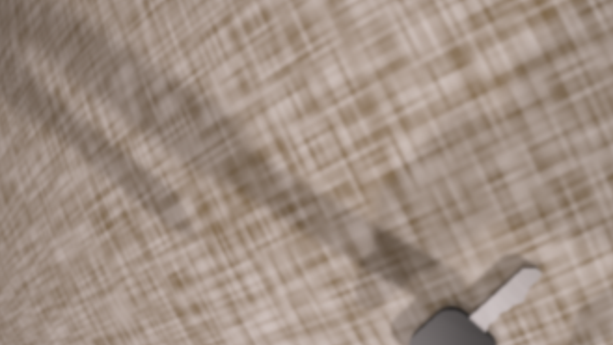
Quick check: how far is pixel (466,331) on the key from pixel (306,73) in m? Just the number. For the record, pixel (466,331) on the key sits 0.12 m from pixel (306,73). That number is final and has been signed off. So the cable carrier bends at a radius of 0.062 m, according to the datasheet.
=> 0.12
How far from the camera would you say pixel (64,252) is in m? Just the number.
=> 0.27
